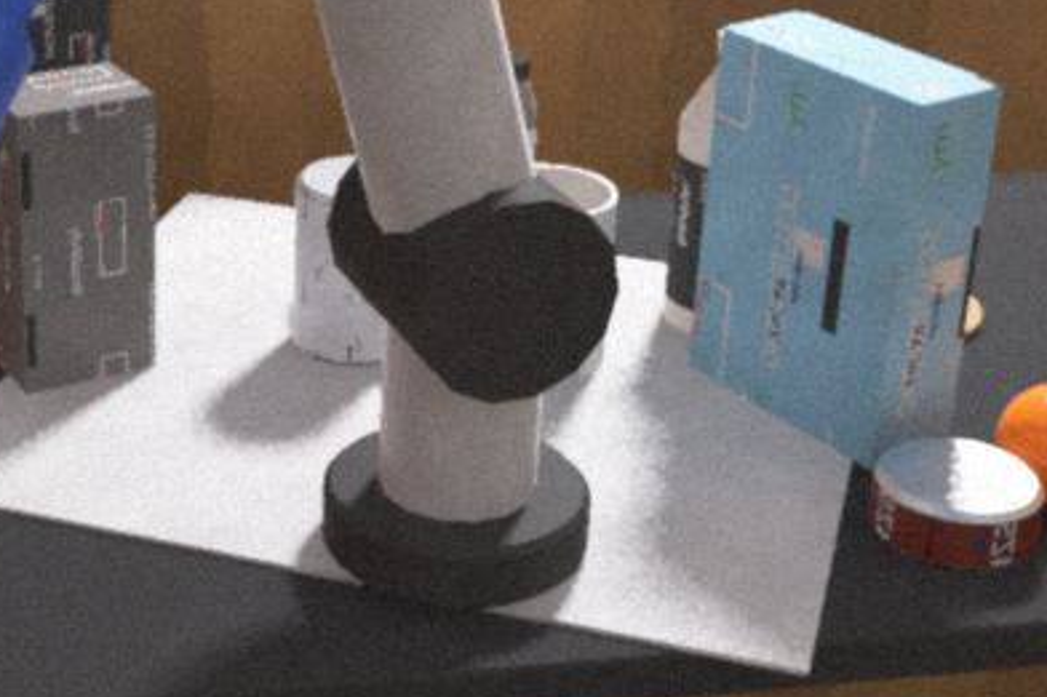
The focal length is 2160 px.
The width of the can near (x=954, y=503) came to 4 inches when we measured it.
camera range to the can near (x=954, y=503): 54 inches.
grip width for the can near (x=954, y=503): 4 inches.
